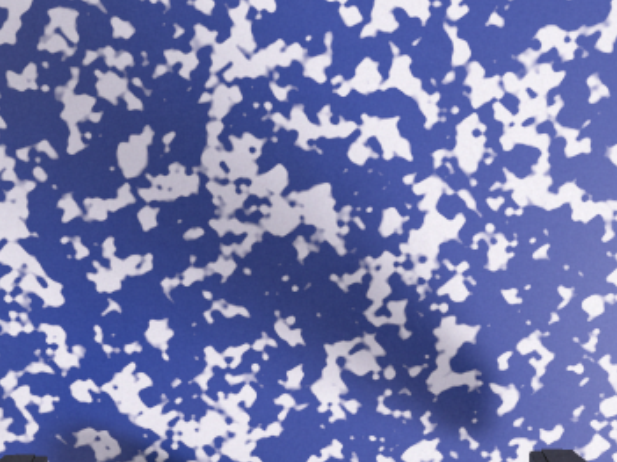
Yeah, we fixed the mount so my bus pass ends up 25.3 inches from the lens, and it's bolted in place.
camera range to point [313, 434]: 6.3 inches
